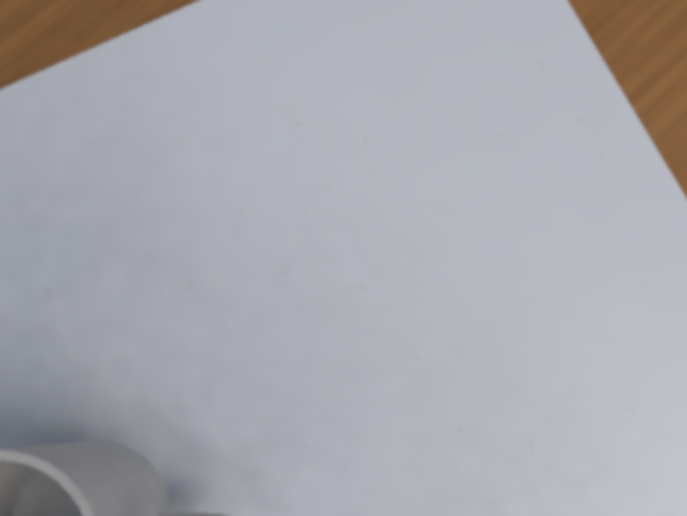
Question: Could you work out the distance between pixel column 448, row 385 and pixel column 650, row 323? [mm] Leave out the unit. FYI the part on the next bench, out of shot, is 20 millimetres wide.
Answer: 98

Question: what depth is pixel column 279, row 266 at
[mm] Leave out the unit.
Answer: 335

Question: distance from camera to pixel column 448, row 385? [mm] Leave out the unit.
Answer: 322

